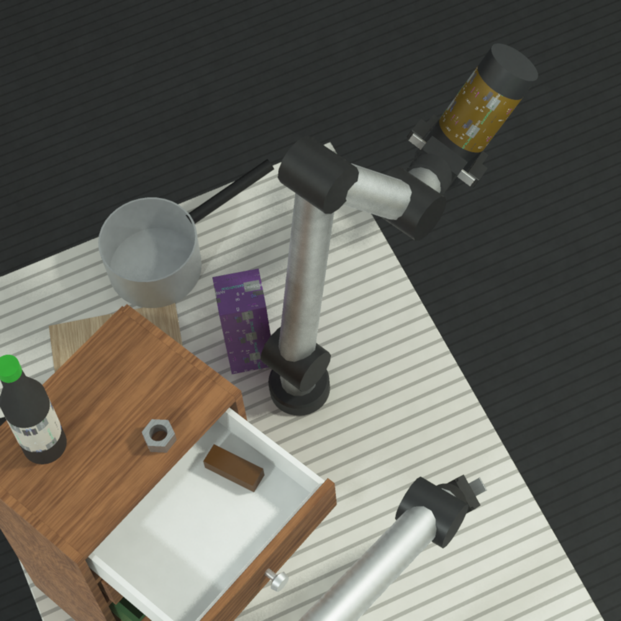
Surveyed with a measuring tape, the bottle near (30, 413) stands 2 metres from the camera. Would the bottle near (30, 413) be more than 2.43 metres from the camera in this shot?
No
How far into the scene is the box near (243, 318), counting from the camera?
The depth is 2.55 metres.
